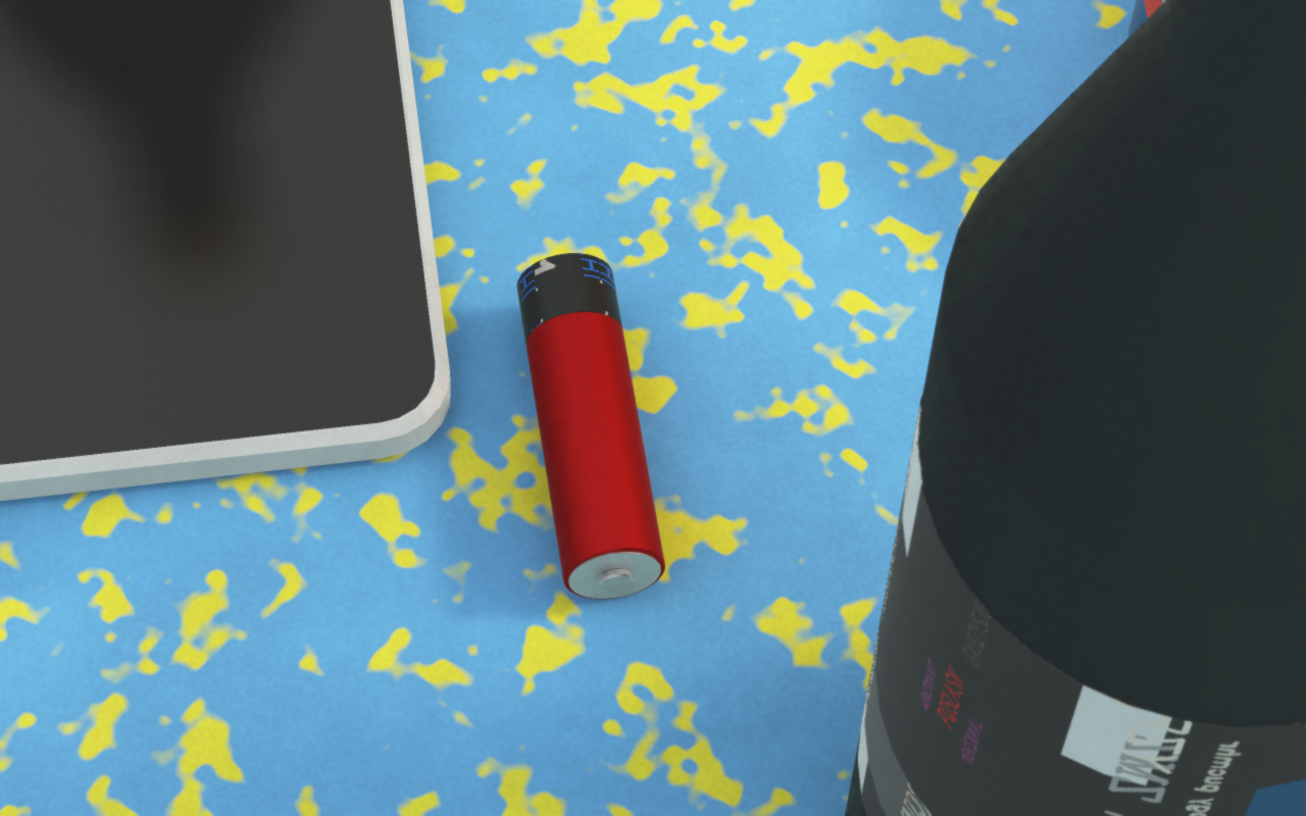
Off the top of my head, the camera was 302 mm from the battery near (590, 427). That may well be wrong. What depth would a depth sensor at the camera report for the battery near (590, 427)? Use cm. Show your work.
Actual span ≈ 1.4 cm
Endpoints: (540, 434), (637, 417)
Span in pixels = √((637 - 540)² + (434 - 417)²) = 98 px
Focal length ≈ 2990 px
Depth = focal length · actual span / span in pixels = 2990 · 1.4 / 98 = 42.7 cm
